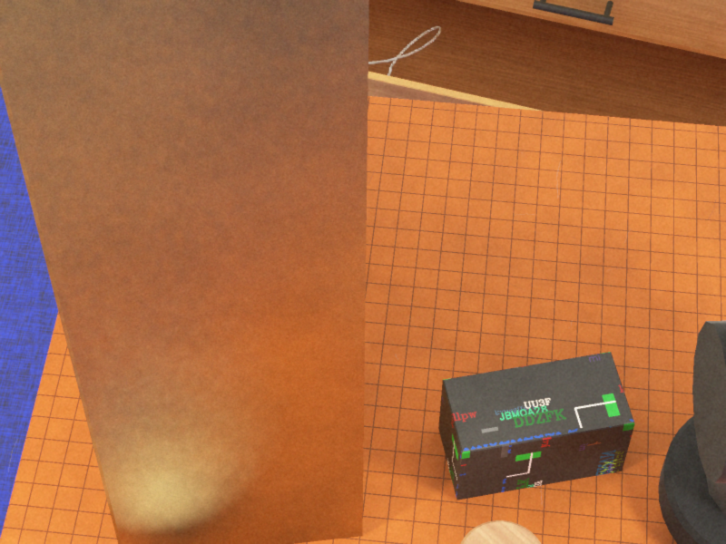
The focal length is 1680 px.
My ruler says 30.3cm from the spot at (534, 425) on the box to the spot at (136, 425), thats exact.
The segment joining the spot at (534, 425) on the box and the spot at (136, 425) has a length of 30.3cm.
